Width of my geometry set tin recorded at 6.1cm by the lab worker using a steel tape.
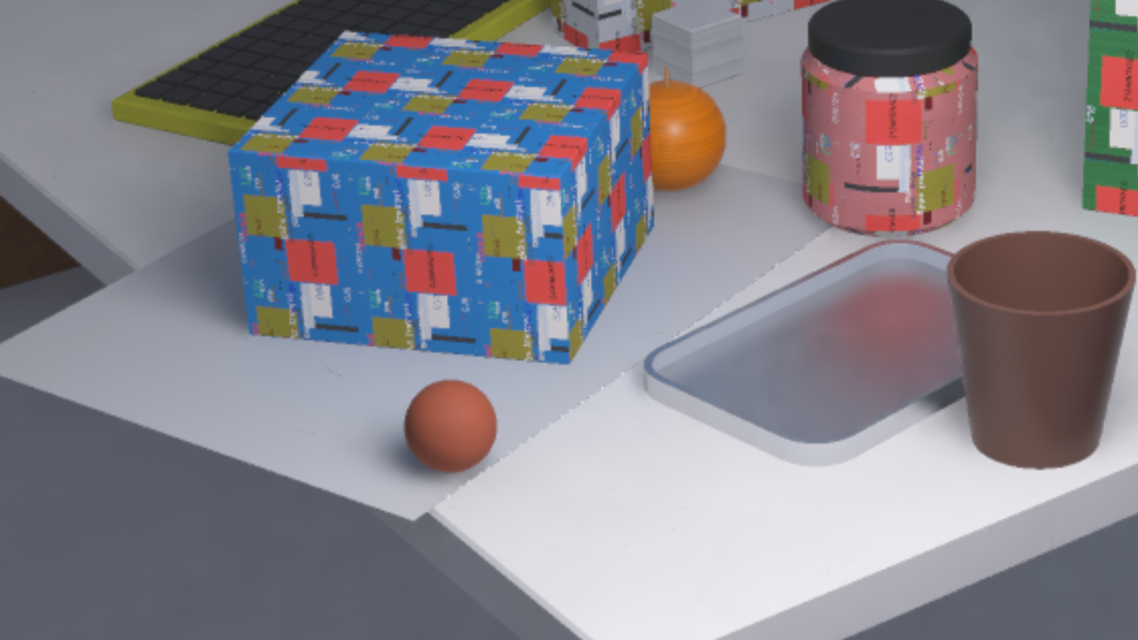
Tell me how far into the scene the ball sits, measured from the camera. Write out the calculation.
Actual size ≈ 3.9 cm
Edges: (418, 458), (482, 394)
Apparent size = √((482 − 418)² + (458 − 394)²) = 91 px
Focal length ≈ 2770 px
Depth = focal length × actual size ÷ apparent size = 2770 × 3.9 ÷ 91 = 118.7 cm
